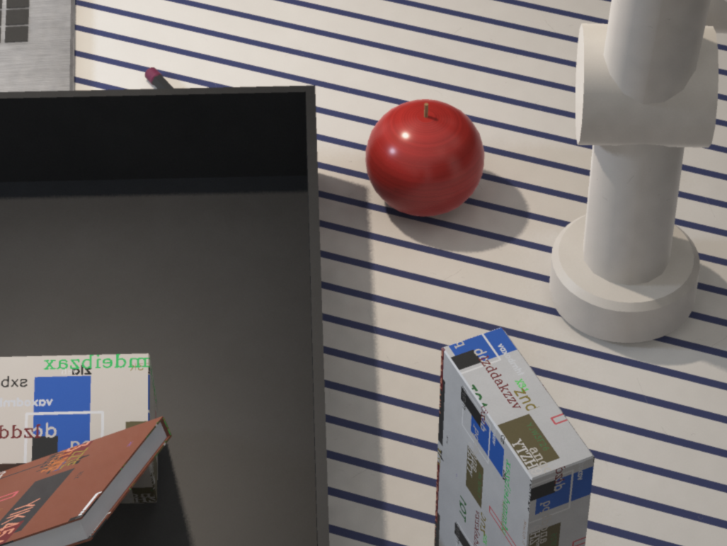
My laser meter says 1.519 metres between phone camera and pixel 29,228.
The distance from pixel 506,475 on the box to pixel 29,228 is 0.477 metres.
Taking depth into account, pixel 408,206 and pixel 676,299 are 0.183 metres apart.
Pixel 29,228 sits 1.519 metres from the camera.
